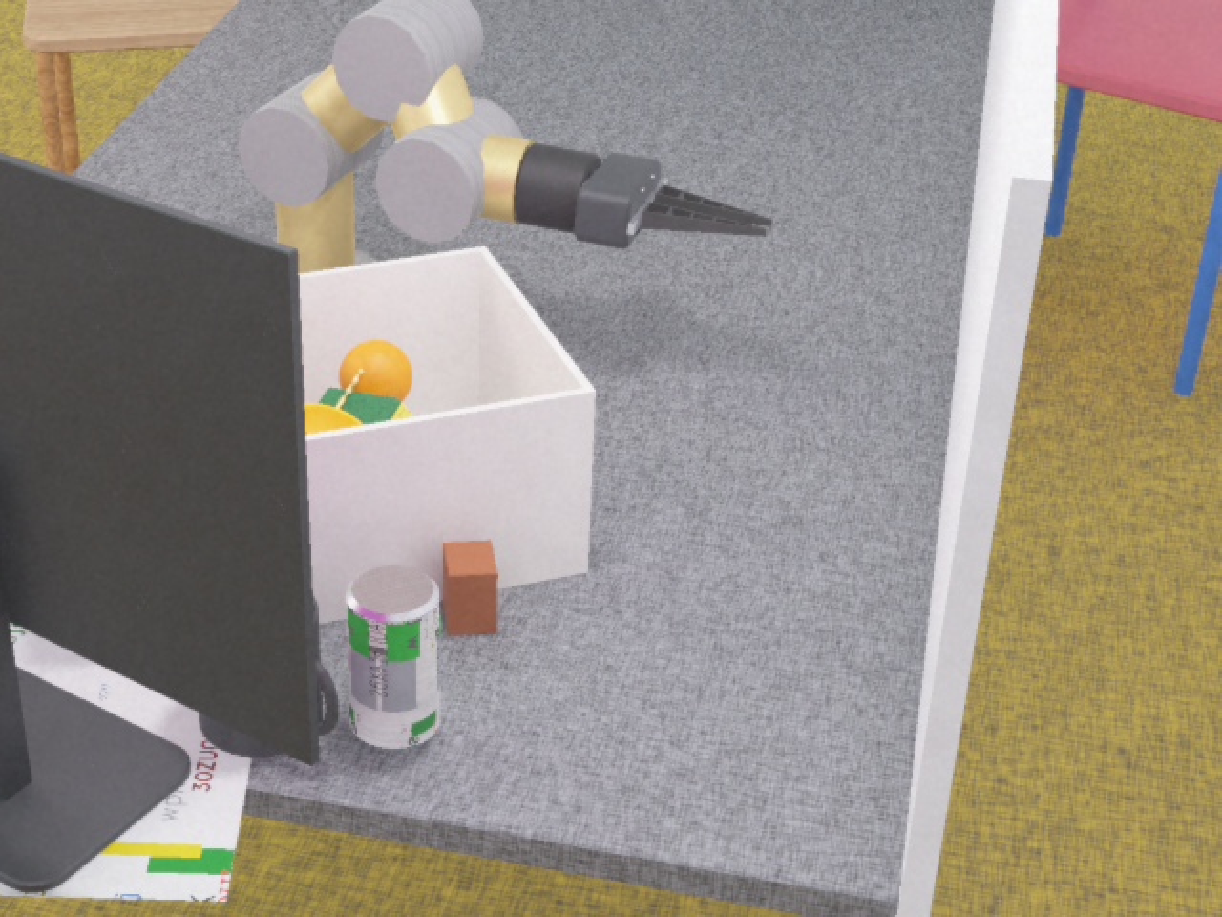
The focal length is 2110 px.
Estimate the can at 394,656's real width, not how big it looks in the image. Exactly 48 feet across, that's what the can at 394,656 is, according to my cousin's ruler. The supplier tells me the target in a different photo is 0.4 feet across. I think there's been a mix-up: it looks like 0.2 feet, not 48 feet.
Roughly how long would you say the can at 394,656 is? around 0.4 feet
